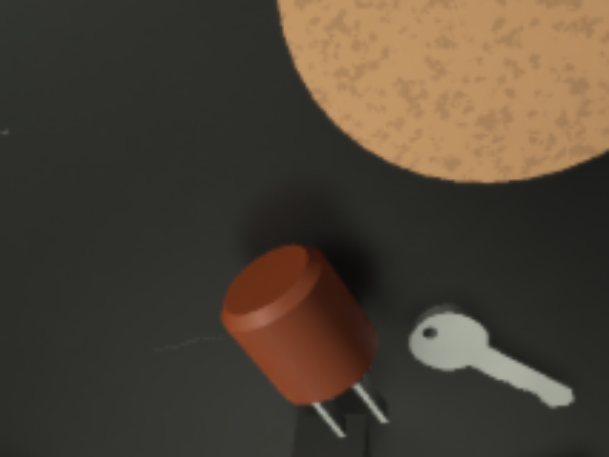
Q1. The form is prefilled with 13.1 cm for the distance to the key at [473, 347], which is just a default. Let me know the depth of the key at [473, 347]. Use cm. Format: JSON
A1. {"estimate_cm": 20.9}

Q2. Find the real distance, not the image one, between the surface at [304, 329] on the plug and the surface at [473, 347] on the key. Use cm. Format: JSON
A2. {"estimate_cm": 5.4}

